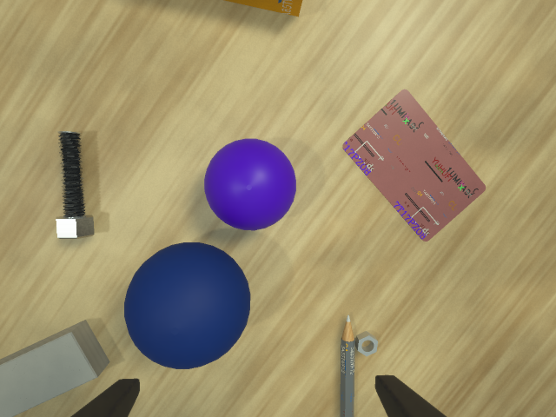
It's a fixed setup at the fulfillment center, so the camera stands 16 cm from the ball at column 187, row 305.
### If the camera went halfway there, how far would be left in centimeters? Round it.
8 cm

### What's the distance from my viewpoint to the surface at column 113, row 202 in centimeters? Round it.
~22 cm

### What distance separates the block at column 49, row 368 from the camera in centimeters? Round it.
~21 cm

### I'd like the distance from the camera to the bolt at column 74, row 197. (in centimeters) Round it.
~20 cm

